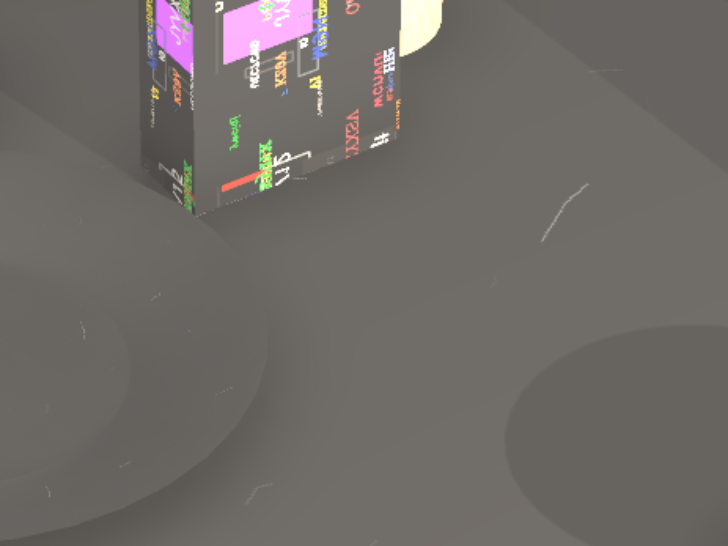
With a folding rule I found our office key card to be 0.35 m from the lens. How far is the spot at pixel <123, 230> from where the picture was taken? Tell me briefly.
Around 2.61 m.
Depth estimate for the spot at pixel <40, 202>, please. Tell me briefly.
2.63 m, roughly.
